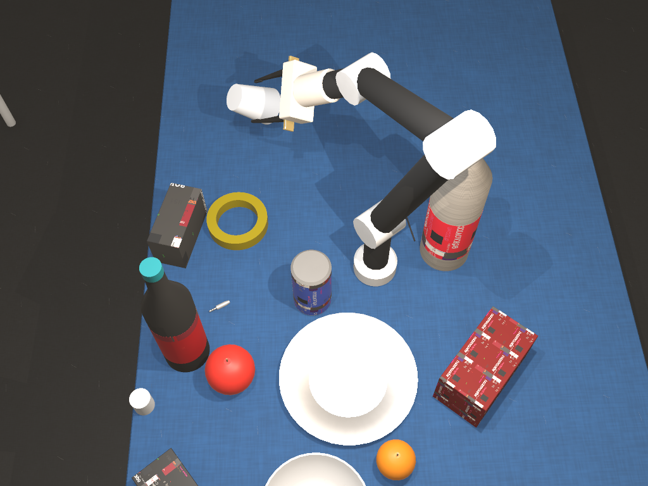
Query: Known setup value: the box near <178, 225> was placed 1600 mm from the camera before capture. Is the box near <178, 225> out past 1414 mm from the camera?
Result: Yes
